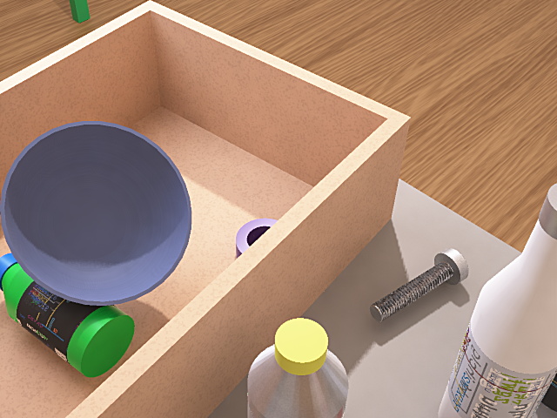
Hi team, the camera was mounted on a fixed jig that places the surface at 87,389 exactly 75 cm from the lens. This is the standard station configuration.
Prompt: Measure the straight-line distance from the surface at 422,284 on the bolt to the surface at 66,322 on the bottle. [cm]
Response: 39.2 cm

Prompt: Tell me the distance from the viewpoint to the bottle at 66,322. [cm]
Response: 72.6 cm

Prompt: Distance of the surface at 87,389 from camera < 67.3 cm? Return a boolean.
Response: False

